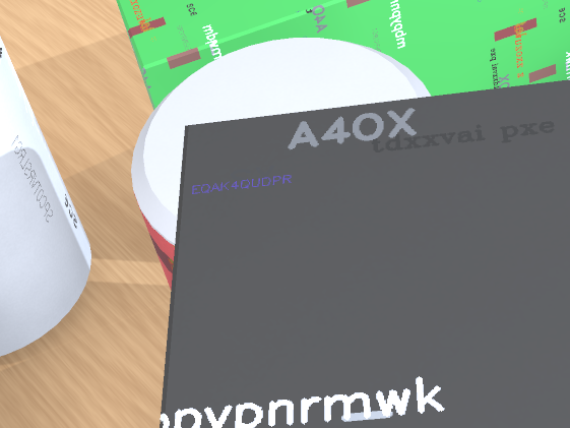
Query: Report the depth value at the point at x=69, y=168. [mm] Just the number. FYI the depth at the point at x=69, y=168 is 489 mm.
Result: 489
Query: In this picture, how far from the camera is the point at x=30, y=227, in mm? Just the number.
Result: 408
